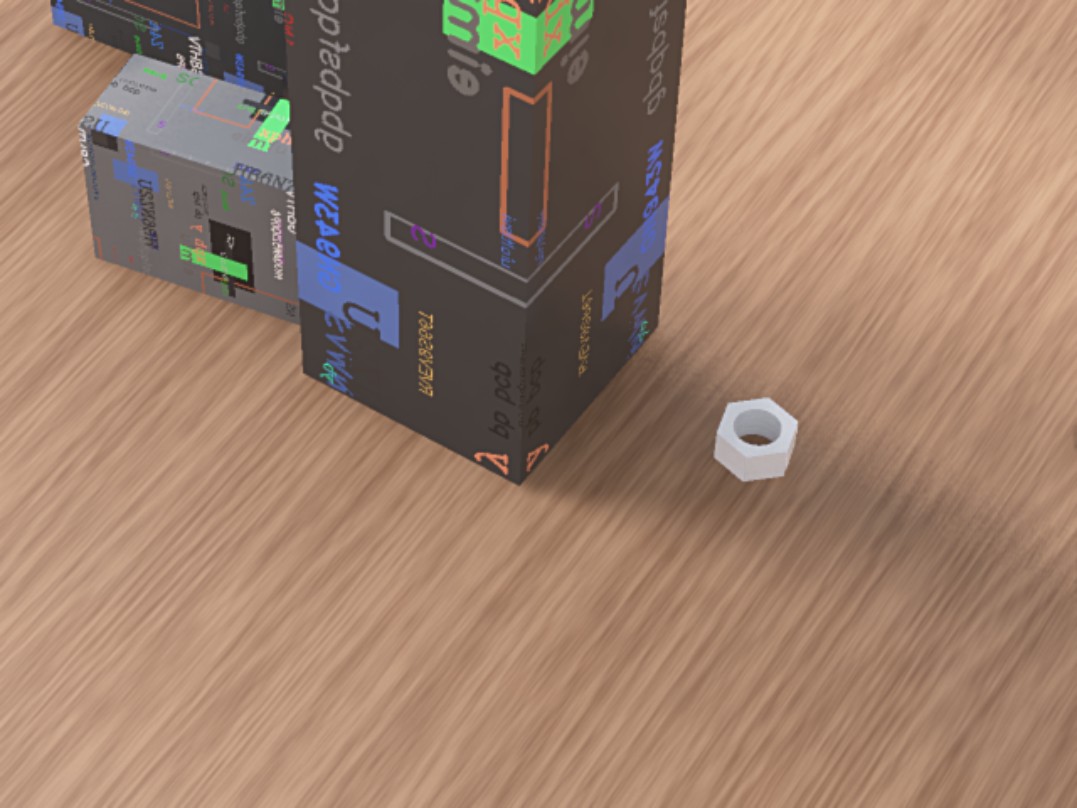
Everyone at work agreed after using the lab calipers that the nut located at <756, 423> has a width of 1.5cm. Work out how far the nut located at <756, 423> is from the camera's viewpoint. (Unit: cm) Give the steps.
Physical span ≈ 1.5 cm (as stated)
Opposite edges: (719, 426), (792, 452)
Span in pixels = √((792 - 719)² + (452 - 426)²) = 77 px
Focal length ≈ 2810 px
Depth = focal length · physical span / span in pixels = 2810 · 1.5 / 77 = 54.7 cm
